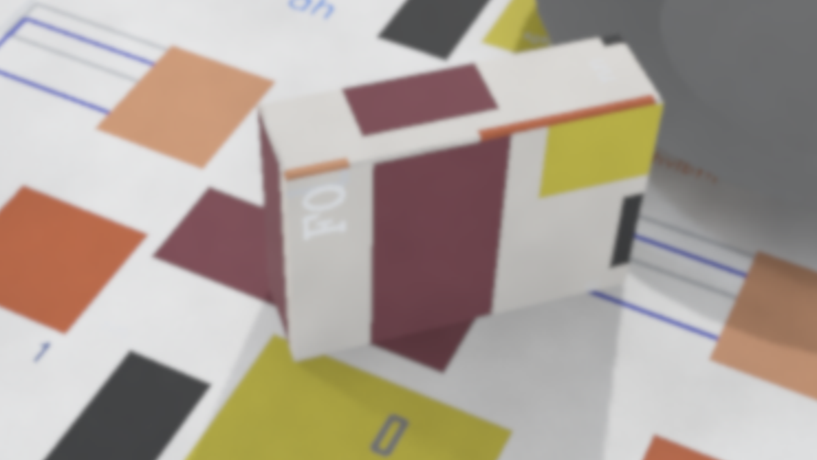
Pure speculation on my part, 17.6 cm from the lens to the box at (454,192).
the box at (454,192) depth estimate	33.1 cm
